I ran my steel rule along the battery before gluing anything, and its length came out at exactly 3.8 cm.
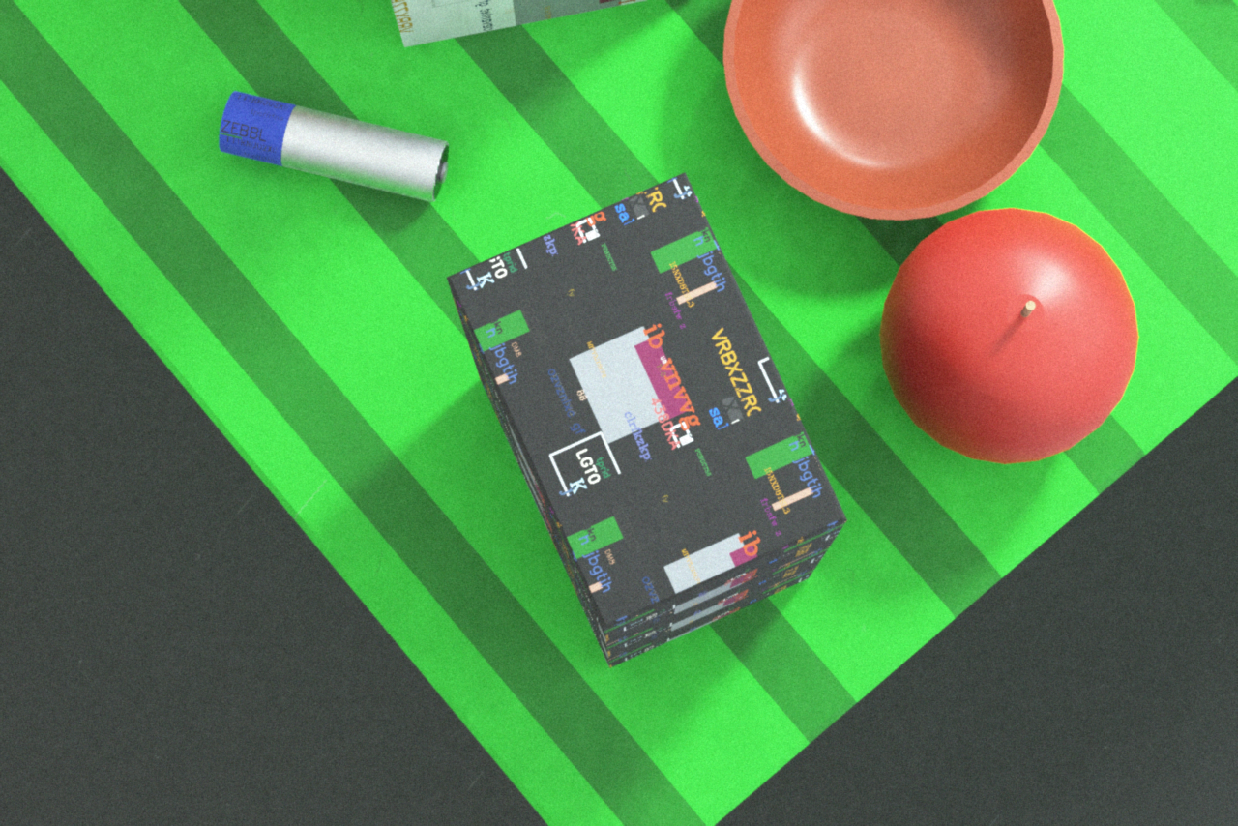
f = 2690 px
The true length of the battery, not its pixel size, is 3.8 cm.
